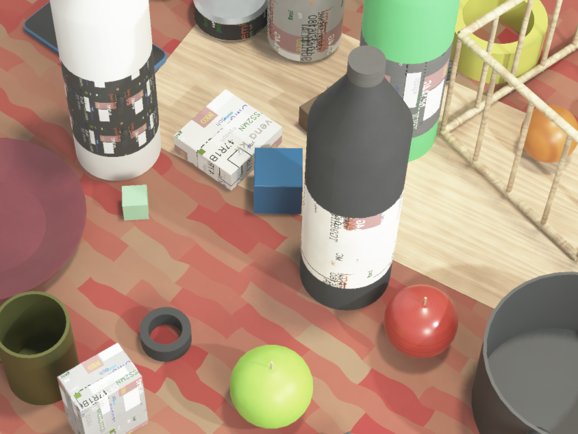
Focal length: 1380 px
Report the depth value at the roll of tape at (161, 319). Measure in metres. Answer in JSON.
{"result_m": 1.3}
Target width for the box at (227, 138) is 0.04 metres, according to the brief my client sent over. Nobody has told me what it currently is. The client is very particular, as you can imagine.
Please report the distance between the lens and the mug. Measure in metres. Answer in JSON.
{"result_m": 1.28}
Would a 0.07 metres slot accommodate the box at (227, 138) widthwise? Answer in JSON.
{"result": false}
